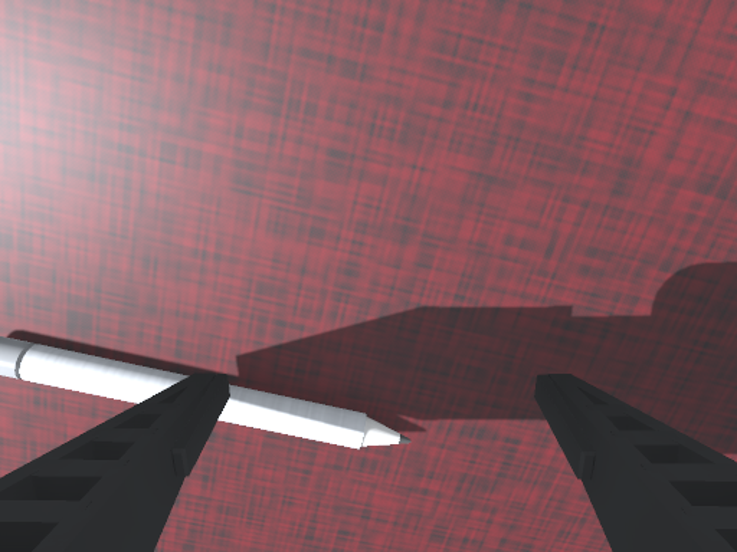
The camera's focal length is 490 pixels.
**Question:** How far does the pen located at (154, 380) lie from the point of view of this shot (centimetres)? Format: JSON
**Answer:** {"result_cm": 10.4}

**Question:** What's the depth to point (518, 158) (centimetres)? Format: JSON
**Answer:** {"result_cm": 9.3}

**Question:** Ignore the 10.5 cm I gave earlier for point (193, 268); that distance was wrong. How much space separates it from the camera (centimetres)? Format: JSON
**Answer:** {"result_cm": 10.1}

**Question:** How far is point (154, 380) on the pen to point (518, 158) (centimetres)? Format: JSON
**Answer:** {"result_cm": 8.7}

